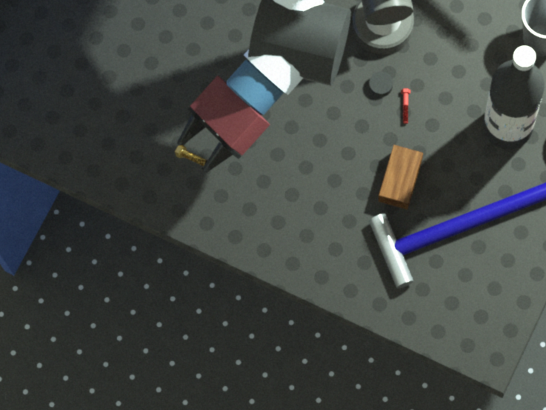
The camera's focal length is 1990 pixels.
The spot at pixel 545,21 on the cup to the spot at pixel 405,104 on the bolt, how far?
Around 0.25 m

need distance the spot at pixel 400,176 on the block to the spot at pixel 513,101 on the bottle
Around 0.24 m

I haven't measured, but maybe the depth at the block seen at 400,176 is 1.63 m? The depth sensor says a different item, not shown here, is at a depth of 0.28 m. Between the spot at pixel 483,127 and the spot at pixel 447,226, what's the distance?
Around 0.17 m

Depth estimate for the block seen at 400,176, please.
Around 2.96 m

